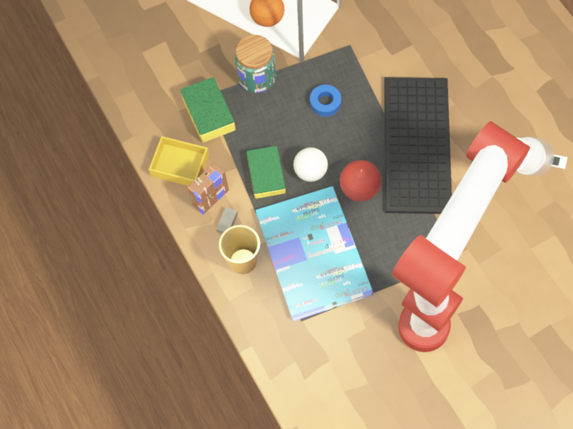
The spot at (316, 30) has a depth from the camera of 2.09 m.
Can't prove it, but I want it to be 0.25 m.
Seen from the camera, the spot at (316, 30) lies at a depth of 2.09 m.
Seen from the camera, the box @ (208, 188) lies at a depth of 1.87 m.
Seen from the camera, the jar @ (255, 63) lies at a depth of 1.95 m.
